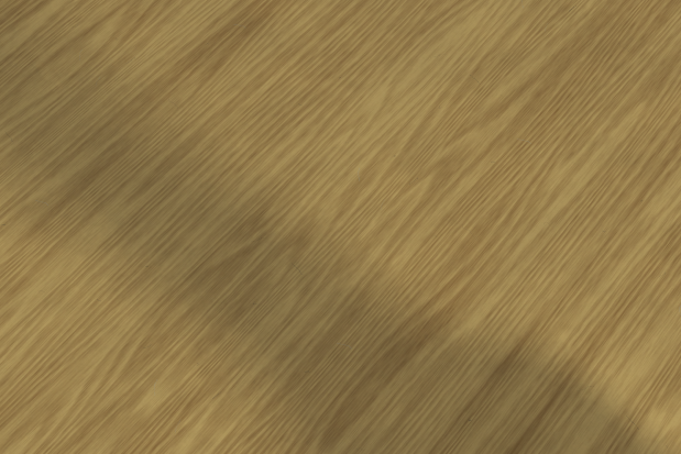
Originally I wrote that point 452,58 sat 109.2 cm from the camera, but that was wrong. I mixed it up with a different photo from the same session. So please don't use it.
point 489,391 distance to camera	105.7 cm
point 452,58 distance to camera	126.3 cm
